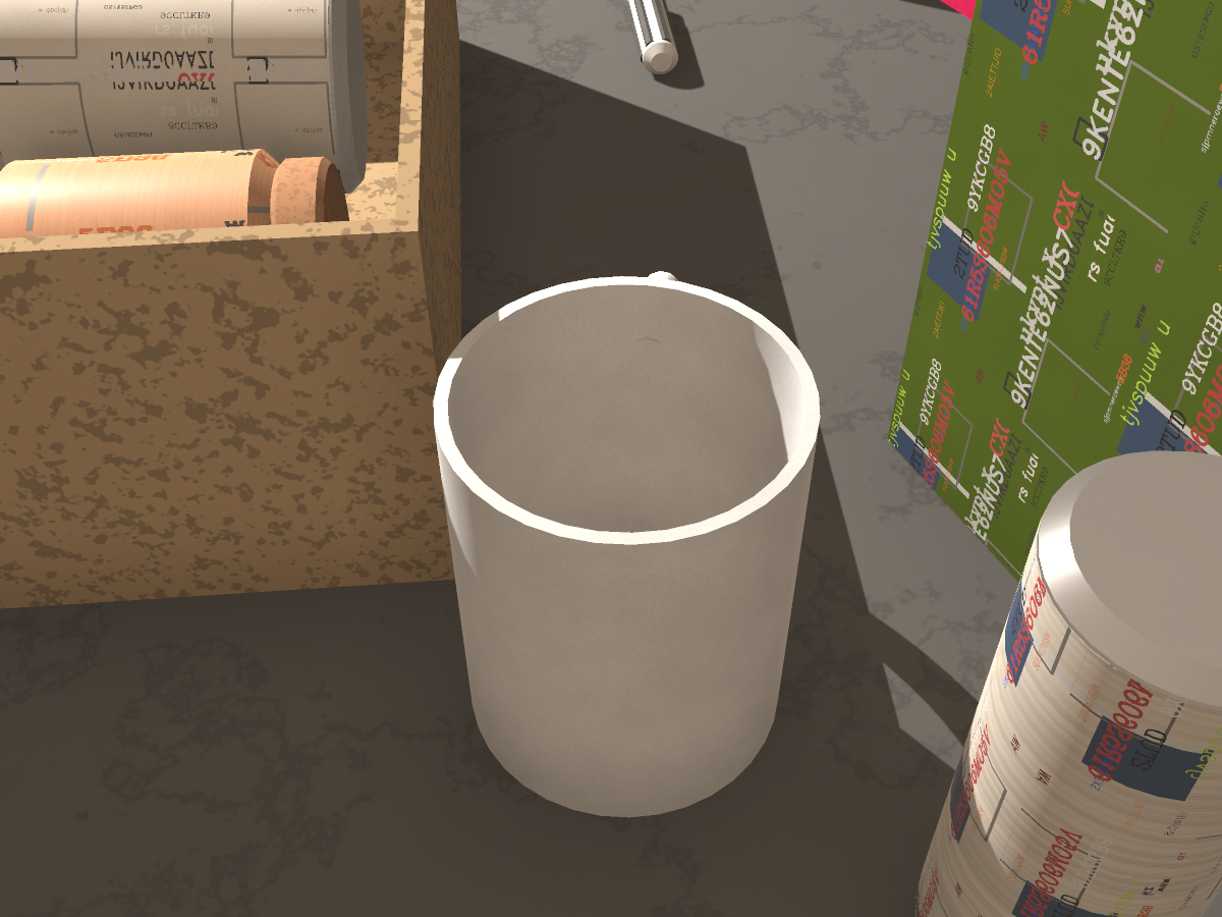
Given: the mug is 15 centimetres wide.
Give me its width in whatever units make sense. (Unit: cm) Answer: 15
